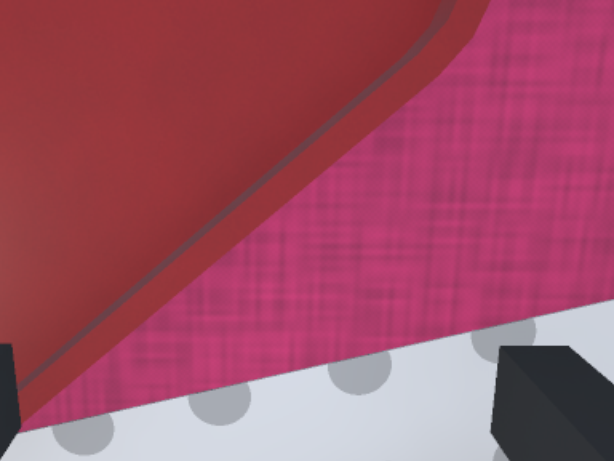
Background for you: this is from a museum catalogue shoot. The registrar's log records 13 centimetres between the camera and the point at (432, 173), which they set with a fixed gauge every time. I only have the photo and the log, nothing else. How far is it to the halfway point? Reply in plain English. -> That comes to 6.5 centimetres.
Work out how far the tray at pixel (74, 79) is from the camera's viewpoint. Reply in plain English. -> 10.9 centimetres.
